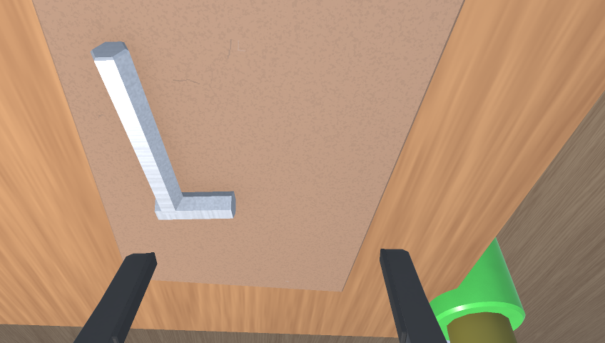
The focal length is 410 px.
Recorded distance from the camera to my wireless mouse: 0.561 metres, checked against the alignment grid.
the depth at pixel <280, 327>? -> 0.458 metres from the camera.
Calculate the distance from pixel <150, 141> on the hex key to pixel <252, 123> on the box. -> 0.03 metres
